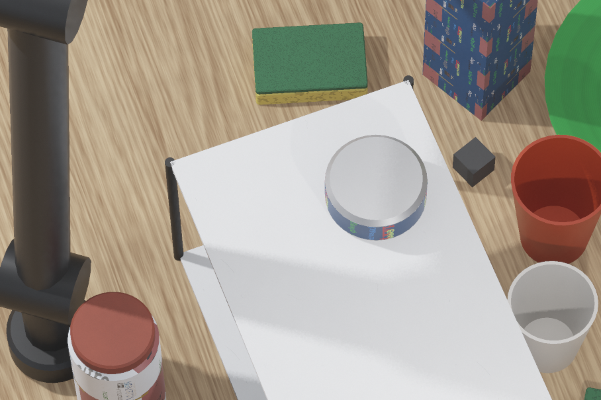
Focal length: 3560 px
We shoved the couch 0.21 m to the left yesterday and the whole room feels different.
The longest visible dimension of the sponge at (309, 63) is 0.1 m.
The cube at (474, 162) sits 3.17 m from the camera.
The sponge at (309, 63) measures 0.07 m across.
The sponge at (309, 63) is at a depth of 3.21 m.
